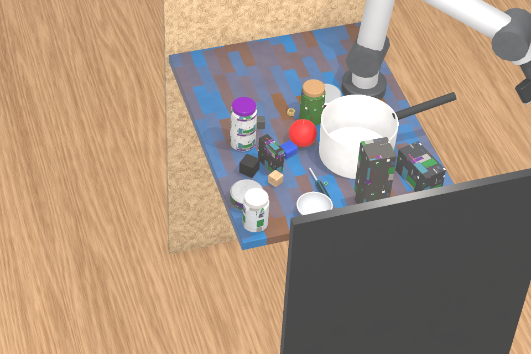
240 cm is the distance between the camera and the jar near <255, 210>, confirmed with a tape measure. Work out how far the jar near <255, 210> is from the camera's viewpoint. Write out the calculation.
Depth ≈ 240.0 cm (from the question)
So the depth is 240.0 cm.
